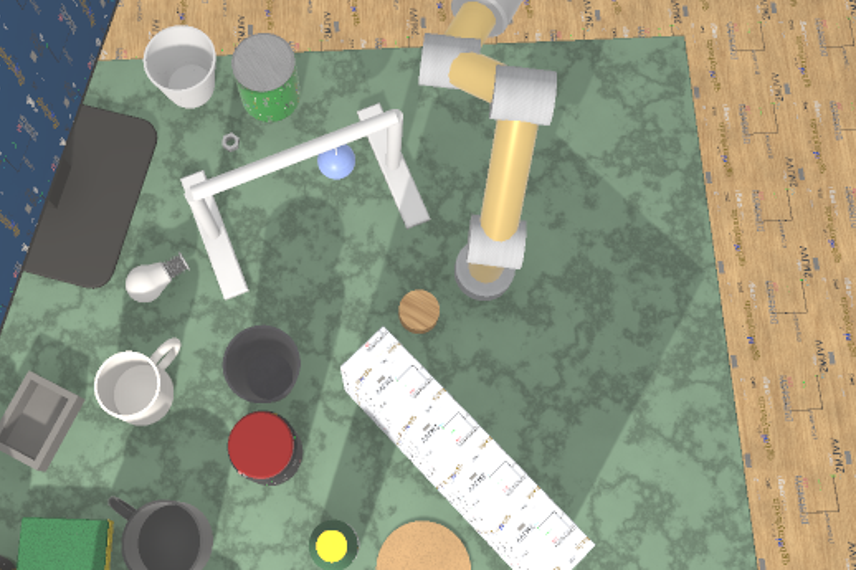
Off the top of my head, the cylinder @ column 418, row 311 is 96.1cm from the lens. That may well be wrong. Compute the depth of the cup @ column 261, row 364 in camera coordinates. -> Maybe 130cm.
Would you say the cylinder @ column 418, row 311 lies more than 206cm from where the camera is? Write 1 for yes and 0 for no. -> 0
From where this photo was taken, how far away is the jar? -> Roughly 115.5cm from the viewpoint.
